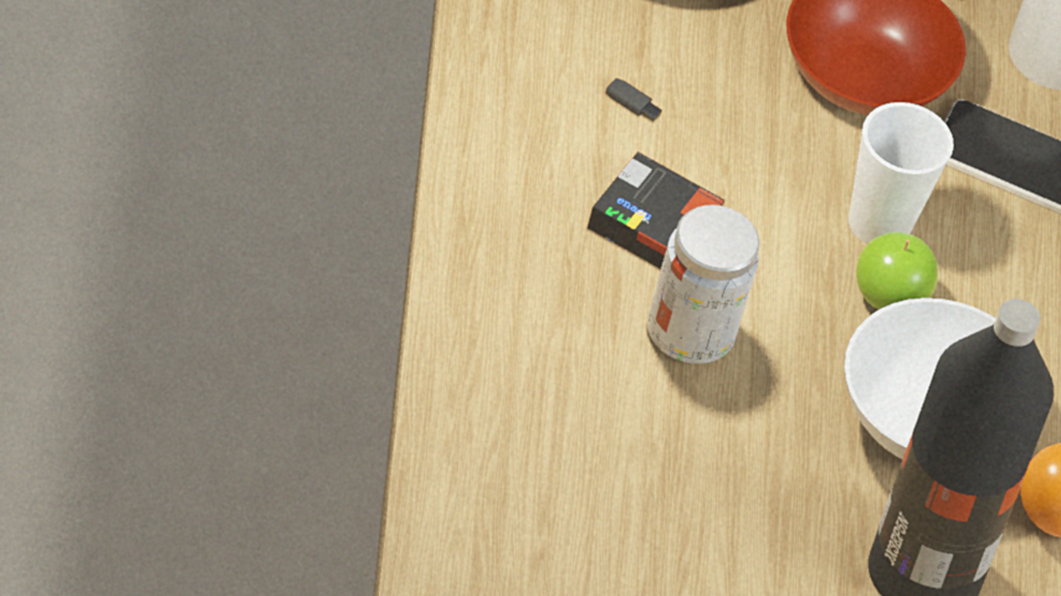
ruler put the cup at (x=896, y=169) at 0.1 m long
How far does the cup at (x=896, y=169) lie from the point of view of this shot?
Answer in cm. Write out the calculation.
Physical span ≈ 10.0 cm (as stated)
Edges: (892, 231), (913, 104)
Span in the image = √((913 − 892)² + (231 − 104)²) = 129 px
Focal length ≈ 5600 px
Distance from the camera = focal length × physical span / span in the image = 5600 × 10.0 / 129 = 434.1 cm
